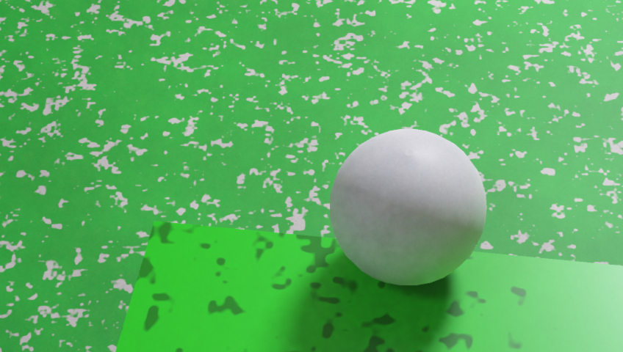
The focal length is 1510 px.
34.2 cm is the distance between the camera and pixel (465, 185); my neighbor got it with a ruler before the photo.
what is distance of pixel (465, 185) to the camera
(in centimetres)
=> 34.2 cm.
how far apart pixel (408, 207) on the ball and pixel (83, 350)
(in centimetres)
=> ~8.4 cm.
